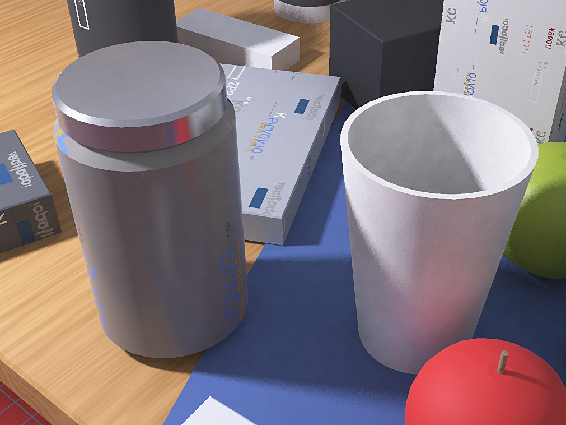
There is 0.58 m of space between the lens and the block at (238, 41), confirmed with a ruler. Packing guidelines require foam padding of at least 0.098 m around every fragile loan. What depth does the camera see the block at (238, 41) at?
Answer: 0.58 m
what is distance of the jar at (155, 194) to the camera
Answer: 0.295 m
